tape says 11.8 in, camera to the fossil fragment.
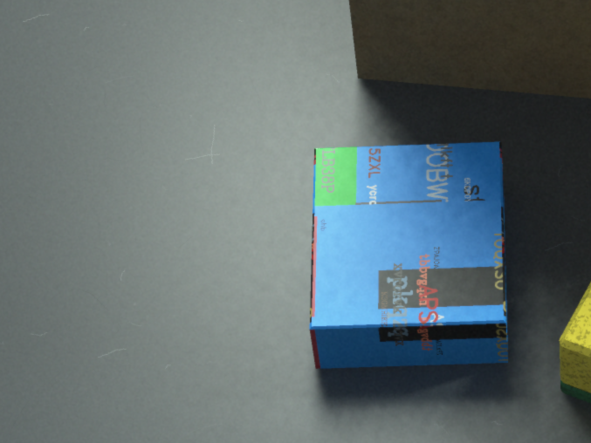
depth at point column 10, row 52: 44.8 in
